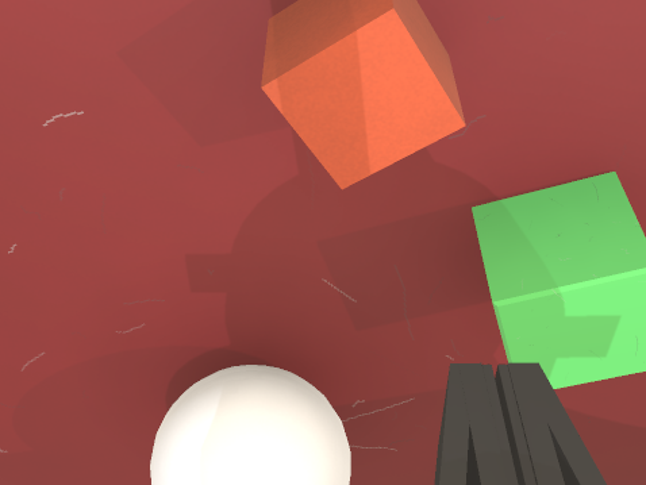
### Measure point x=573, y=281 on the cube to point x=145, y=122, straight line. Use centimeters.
10.2 centimeters

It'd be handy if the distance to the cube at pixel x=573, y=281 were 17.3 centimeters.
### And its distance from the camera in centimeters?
16.7 centimeters

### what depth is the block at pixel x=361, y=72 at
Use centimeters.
14.1 centimeters

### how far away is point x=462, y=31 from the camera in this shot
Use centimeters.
16.6 centimeters

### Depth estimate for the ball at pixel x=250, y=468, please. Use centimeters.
19.4 centimeters

